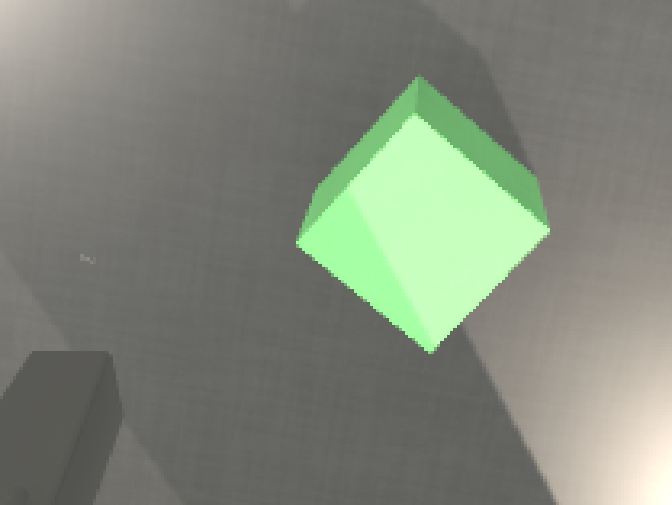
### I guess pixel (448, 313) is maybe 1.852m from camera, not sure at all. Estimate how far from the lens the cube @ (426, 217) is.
0.175m

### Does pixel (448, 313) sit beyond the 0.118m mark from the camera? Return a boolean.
True

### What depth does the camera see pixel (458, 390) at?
0.216m

